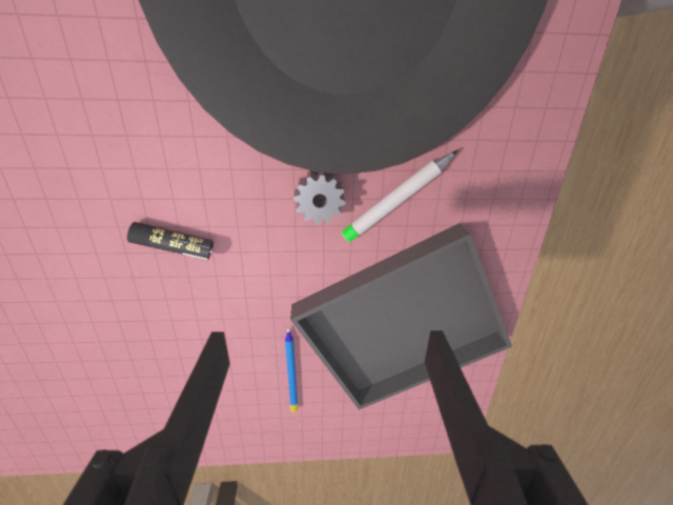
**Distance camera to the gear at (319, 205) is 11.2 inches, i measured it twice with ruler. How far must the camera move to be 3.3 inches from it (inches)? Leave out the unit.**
7.9

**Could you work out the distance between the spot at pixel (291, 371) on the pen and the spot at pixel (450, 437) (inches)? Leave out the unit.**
10.7

